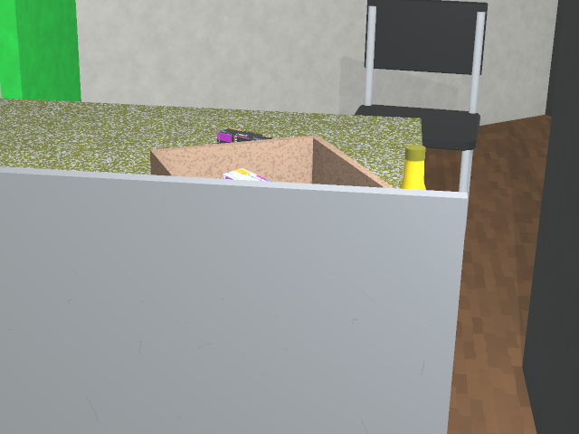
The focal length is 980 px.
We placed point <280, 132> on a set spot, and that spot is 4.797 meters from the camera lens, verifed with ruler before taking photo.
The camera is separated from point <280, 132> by 4.797 meters.
